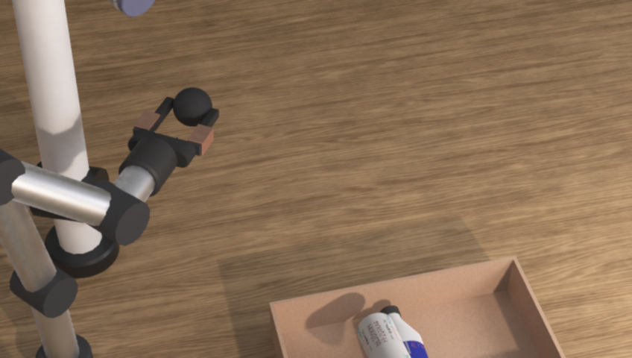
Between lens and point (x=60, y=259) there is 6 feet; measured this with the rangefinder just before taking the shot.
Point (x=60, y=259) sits 6 feet from the camera.
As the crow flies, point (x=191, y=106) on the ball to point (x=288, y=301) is 1 foot.
